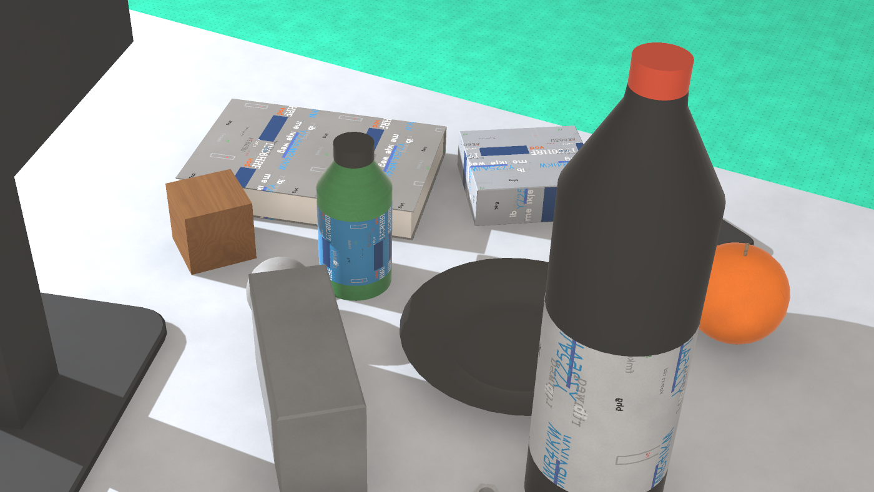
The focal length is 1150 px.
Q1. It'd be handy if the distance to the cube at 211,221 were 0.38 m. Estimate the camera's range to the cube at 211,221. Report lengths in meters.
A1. around 0.89 m

